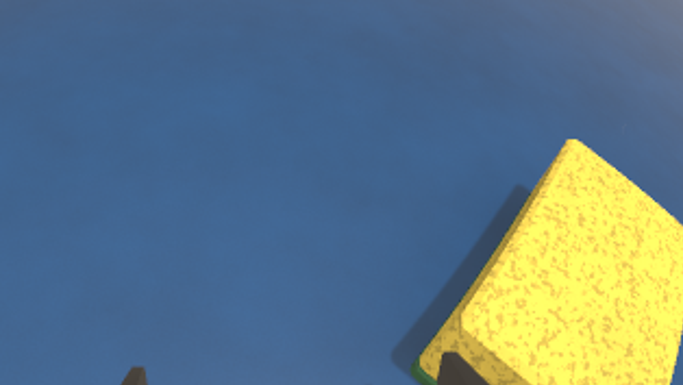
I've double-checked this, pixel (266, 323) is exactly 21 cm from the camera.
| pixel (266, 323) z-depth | 21 cm |
